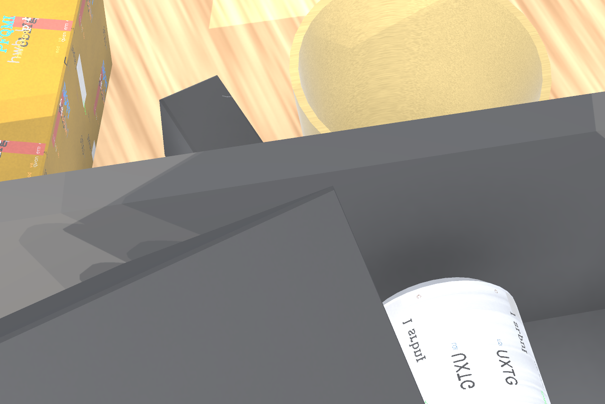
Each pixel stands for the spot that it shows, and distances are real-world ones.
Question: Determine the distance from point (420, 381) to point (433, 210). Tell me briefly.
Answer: Roughly 5.3 cm in a straight line.

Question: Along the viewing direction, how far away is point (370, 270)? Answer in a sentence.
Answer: Its depth is about 43.8 cm.

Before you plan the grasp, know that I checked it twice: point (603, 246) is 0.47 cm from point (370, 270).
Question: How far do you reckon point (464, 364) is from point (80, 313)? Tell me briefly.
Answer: Roughly 19.2 cm.

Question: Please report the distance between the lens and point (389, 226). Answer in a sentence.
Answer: The depth is 41.8 cm.

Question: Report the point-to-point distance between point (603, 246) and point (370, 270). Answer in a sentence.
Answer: Roughly 8.1 cm. The 0.47 cm figure must have the wrong number or unit.

